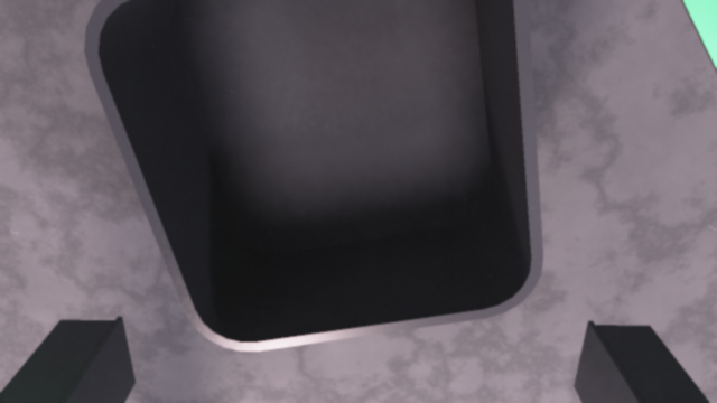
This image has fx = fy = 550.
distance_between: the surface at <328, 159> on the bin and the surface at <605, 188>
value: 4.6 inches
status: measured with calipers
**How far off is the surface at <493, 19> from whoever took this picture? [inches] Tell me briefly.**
The surface at <493, 19> sits 6.7 inches from the camera.

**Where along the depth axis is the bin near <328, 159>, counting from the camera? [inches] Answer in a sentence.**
Relative to the camera, the bin near <328, 159> sits at a depth of 8.8 inches.

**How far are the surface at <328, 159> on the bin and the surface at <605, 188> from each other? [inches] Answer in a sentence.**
The Euclidean distance from the surface at <328, 159> on the bin to the surface at <605, 188> measures 4.6 inches.

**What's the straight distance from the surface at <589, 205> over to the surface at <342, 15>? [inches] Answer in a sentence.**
The distance from the surface at <589, 205> to the surface at <342, 15> is 5.1 inches.

